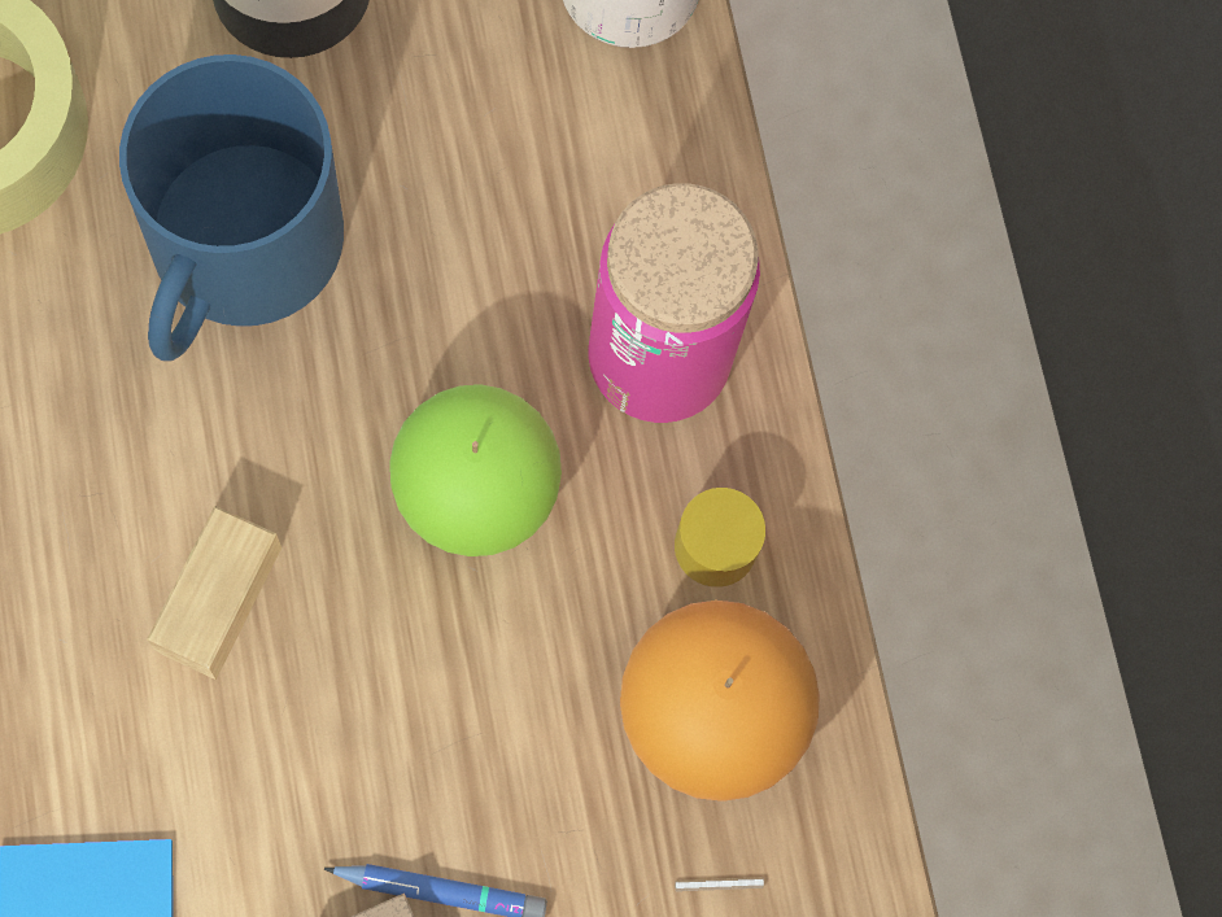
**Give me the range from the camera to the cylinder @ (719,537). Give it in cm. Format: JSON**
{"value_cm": 107}

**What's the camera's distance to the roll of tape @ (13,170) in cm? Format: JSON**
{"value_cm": 111}

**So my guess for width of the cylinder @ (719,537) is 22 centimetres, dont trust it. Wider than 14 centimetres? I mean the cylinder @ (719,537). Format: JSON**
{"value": false}

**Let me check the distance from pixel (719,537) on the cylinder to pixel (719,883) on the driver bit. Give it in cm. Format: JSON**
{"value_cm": 14}

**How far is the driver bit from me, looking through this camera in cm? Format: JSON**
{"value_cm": 106}

